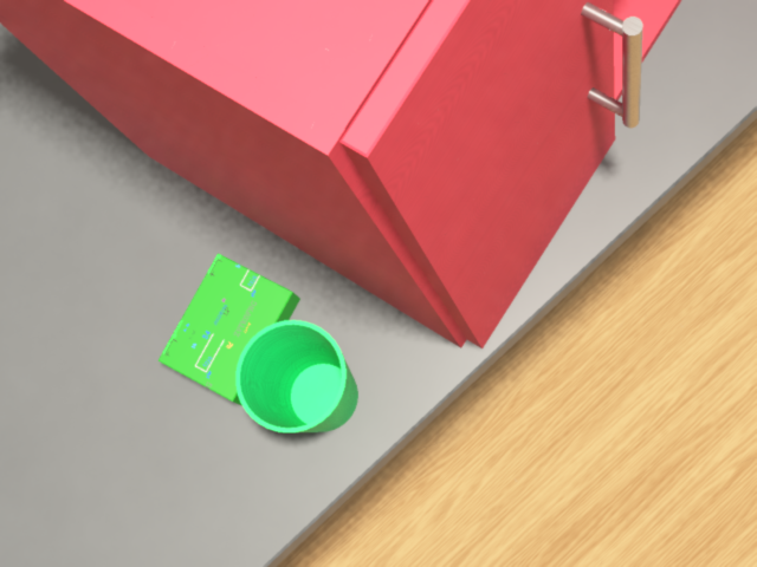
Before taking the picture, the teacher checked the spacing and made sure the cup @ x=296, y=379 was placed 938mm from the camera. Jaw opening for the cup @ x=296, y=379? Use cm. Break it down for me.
Depth ≈ 93.8 cm (as stated)
Endpoints: (235, 376), (353, 376)
Size in the image = 353 - 235 = 118 px
Focal length ≈ 1340 px
Physical size = depth · size in the image / focal length = 93.8 · 118 / 1340 = 8.3 cm
